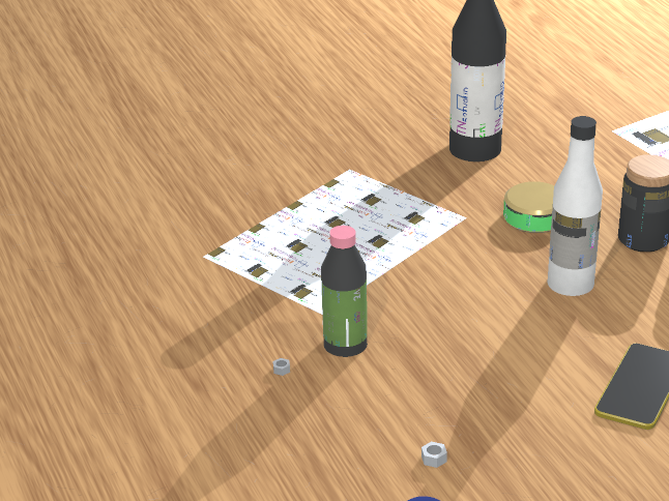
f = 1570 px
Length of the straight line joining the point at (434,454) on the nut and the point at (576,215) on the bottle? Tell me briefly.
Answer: Close to 0.39 meters.
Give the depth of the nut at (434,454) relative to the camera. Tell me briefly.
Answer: That's 1.72 meters.
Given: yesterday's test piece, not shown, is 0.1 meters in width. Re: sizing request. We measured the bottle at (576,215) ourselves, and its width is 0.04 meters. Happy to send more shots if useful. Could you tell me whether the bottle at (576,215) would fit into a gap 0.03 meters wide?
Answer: No.
